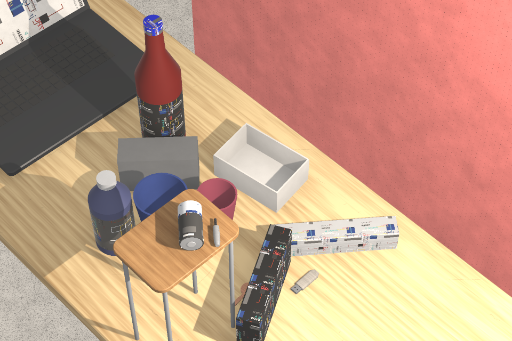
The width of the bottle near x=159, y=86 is 0.07 meters.
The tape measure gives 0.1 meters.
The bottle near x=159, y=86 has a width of 0.1 meters.
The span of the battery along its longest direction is 0.09 meters.
